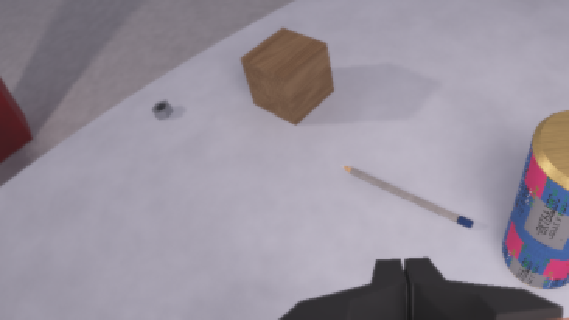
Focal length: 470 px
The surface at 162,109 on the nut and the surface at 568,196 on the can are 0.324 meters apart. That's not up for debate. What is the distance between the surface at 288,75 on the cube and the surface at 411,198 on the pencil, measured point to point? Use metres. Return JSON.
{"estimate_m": 0.118}
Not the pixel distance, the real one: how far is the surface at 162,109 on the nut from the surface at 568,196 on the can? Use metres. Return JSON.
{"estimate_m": 0.324}
